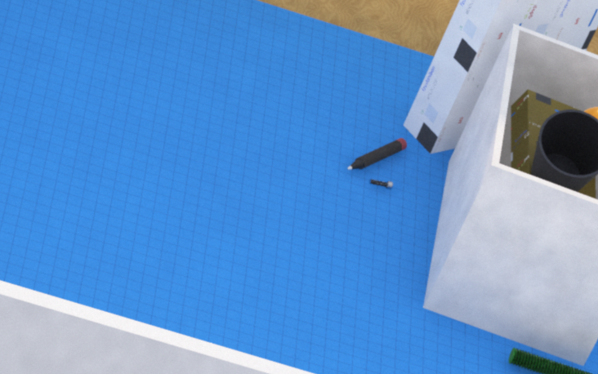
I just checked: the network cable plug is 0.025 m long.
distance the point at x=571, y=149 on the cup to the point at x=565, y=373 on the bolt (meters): 0.26
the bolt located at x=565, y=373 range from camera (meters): 3.38
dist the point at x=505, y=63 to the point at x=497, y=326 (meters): 0.31
